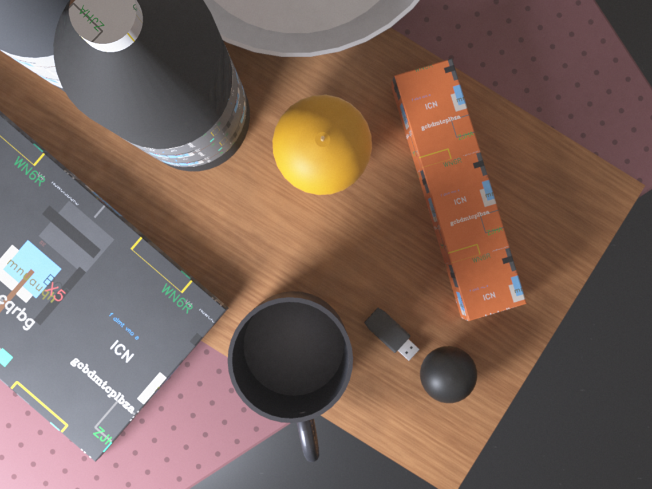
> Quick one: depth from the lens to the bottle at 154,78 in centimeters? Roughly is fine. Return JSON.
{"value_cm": 46}
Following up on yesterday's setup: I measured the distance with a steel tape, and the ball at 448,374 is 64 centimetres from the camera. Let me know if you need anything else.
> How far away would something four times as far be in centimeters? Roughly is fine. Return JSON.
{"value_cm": 256}
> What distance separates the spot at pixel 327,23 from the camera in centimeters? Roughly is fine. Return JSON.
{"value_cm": 68}
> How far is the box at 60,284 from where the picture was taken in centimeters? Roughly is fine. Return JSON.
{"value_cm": 66}
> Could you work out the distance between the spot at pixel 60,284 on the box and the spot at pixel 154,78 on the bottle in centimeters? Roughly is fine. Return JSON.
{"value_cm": 27}
